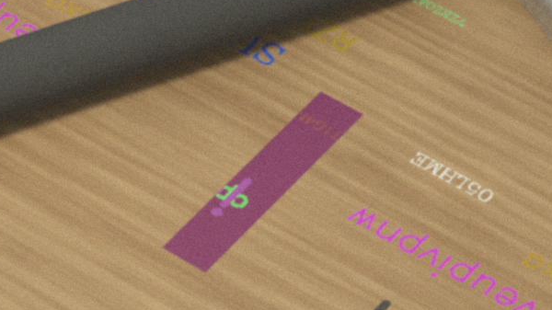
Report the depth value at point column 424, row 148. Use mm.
1075 millimetres

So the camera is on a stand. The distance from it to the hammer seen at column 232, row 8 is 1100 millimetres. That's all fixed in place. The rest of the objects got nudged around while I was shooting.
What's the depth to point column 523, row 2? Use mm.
1127 millimetres

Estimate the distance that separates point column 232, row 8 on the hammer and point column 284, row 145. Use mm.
50 millimetres

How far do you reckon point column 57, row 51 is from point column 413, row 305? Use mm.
145 millimetres

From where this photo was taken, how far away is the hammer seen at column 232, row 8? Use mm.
1100 millimetres

